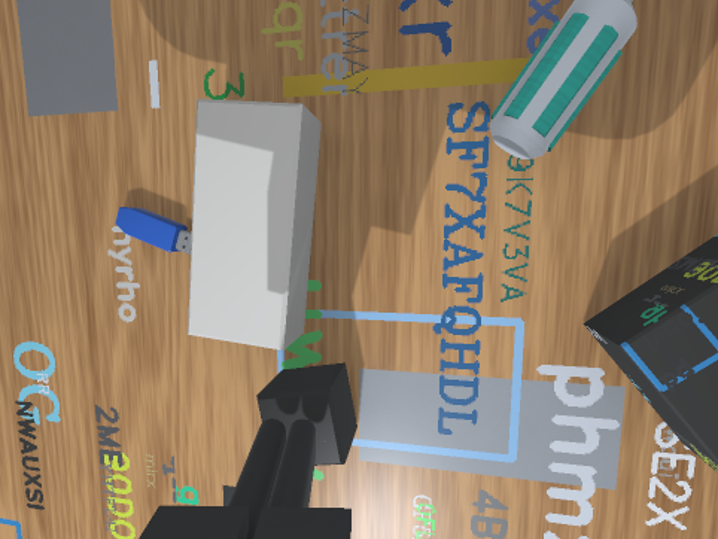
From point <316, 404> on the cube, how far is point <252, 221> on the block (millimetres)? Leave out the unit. 64
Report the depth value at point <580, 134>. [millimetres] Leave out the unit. 128
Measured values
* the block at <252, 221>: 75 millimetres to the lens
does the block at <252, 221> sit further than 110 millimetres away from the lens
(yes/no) No.
